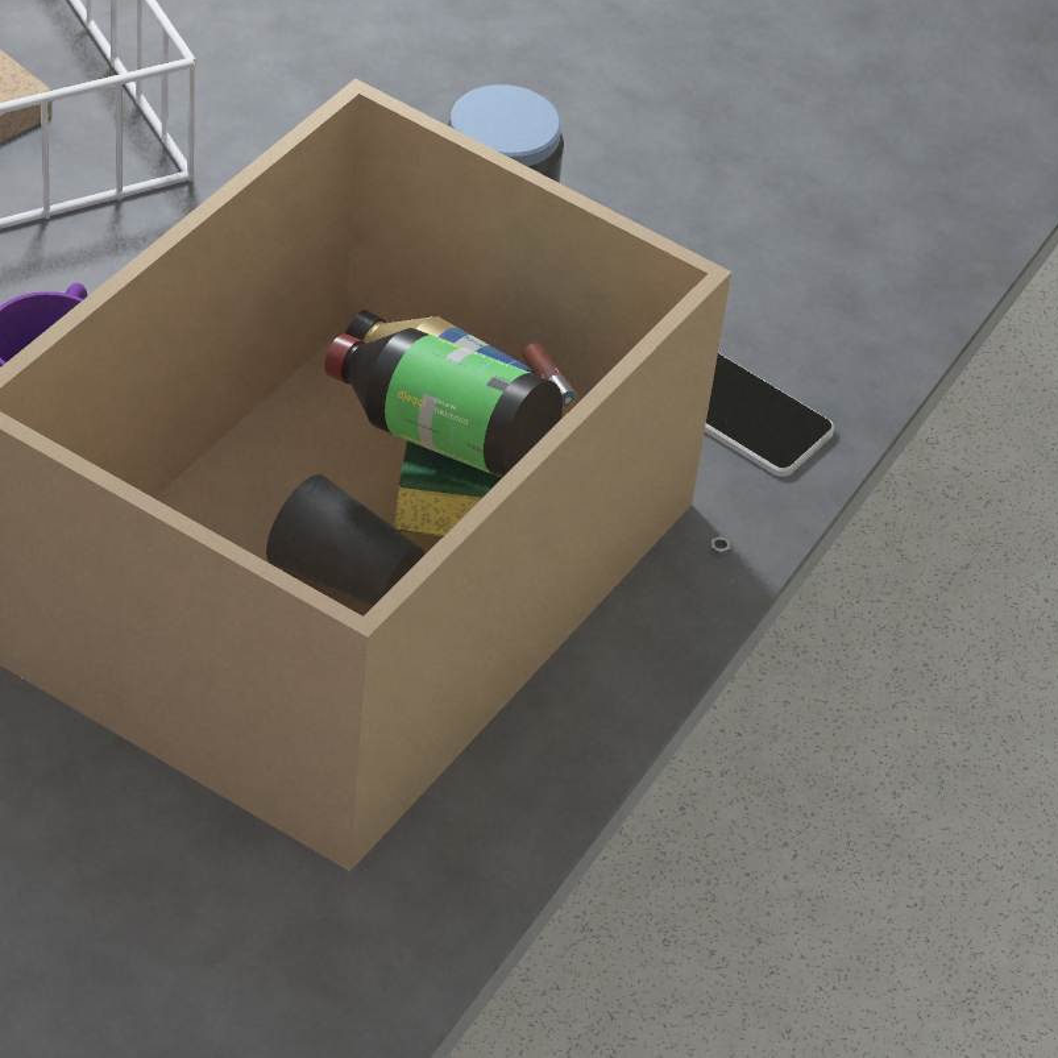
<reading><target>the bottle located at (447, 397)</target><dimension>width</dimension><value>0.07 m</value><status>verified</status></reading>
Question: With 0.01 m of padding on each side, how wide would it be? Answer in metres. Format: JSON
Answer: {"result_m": 0.09}

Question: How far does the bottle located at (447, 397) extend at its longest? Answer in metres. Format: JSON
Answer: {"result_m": 0.16}

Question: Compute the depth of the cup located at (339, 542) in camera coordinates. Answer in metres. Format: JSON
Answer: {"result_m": 2.24}

